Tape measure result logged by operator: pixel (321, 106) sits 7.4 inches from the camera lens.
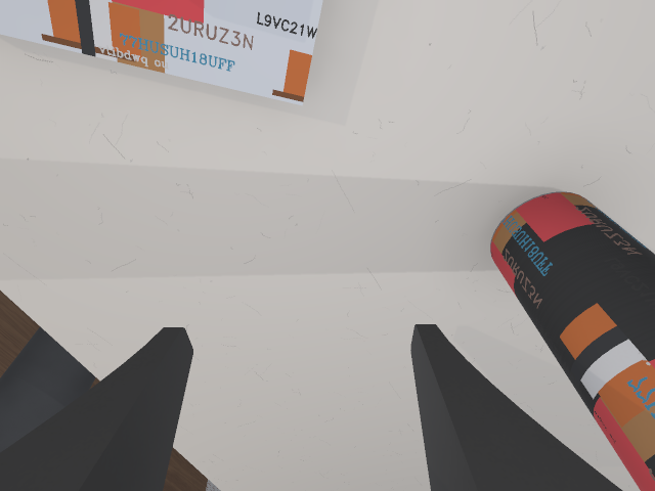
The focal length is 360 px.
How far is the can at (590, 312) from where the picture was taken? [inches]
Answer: 6.3 inches
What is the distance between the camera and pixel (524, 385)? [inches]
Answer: 13.7 inches
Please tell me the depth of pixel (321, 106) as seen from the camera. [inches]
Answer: 7.4 inches
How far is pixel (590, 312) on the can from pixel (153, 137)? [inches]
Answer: 9 inches
